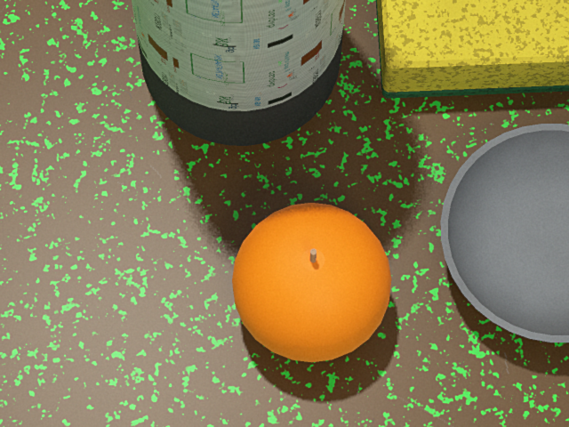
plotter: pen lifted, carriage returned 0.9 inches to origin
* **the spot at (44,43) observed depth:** 36.2 inches
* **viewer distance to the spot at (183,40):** 31.9 inches
